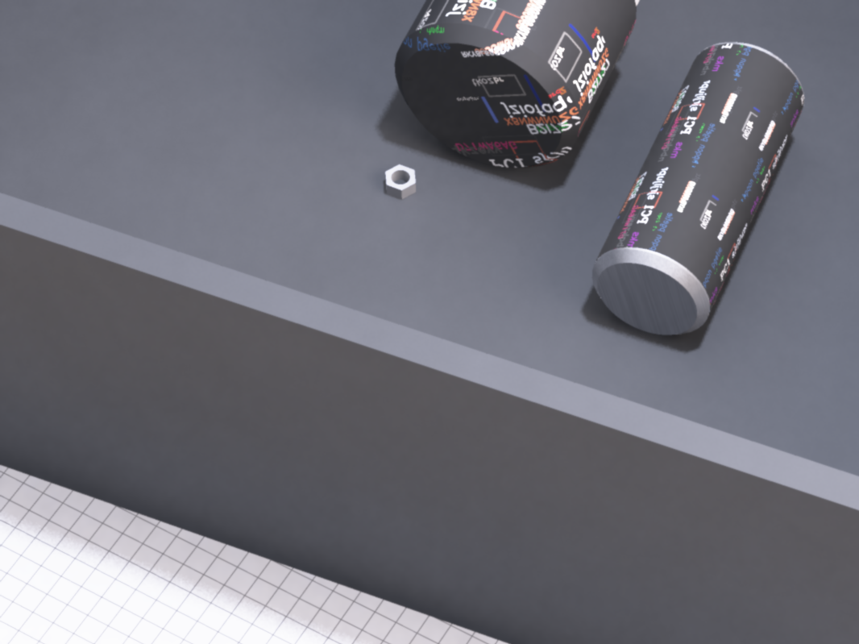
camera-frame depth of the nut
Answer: about 136 centimetres
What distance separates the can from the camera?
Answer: about 129 centimetres
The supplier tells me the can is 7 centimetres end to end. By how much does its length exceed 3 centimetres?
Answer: 4 centimetres
